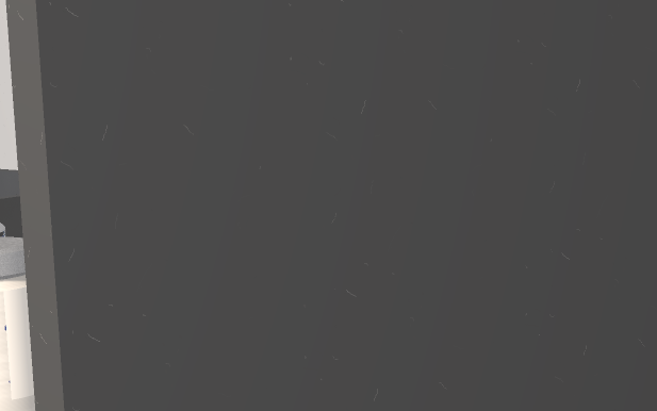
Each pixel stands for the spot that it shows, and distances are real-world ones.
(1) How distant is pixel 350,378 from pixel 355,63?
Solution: About 106 mm.
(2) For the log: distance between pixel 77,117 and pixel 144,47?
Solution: About 32 mm.
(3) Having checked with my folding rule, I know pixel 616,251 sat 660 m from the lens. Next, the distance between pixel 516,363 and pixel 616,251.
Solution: About 62 mm.
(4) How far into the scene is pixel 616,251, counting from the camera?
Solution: I think there's been a mix-up: it looks like 657 mm, not 660 m.
